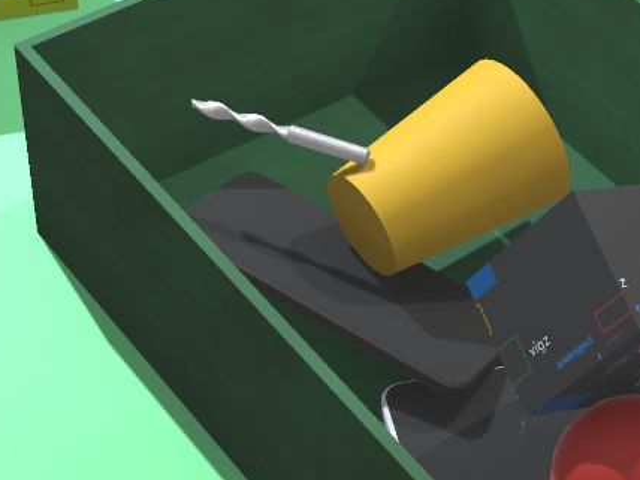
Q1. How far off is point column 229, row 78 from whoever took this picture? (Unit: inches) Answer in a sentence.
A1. It's roughly 44.3 inches from the lens.

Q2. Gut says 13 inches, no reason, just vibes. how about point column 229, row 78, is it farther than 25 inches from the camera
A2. Yes.

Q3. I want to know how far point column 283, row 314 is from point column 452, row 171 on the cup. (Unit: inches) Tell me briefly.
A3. Roughly 4.4 inches in a straight line.

